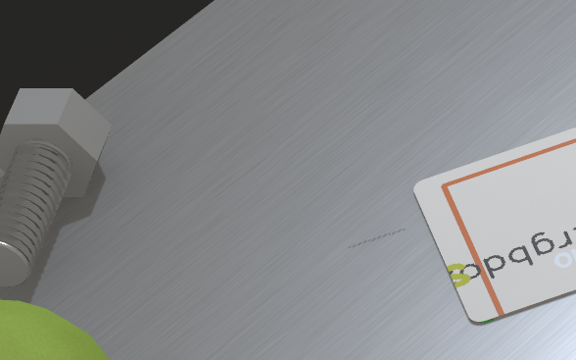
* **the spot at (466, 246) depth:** 82.5 cm
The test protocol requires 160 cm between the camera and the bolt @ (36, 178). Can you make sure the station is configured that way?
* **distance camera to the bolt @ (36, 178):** 85.1 cm
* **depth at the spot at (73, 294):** 84.5 cm
